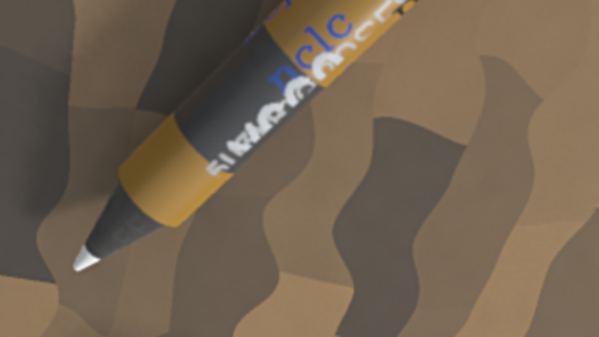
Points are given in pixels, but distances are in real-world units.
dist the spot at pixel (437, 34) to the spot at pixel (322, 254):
2 inches
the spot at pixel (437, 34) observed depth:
7 inches
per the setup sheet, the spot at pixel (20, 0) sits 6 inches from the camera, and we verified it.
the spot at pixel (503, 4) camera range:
6 inches
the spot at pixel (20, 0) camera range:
6 inches
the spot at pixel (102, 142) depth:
6 inches
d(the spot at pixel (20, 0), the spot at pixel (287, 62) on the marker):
2 inches
